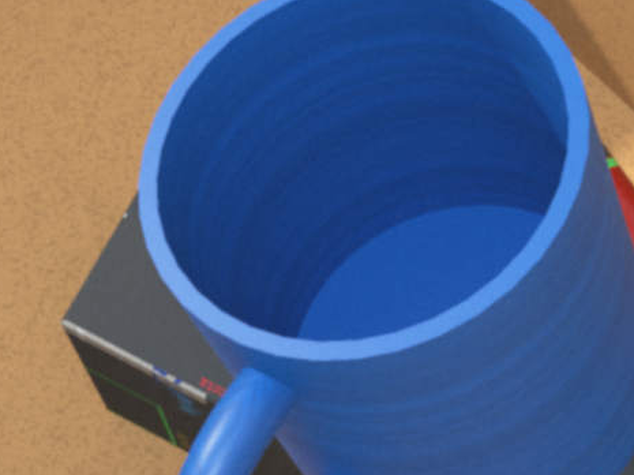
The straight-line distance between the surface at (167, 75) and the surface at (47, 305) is 0.064 metres.
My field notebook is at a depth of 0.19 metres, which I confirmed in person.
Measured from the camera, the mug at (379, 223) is 0.386 metres away.
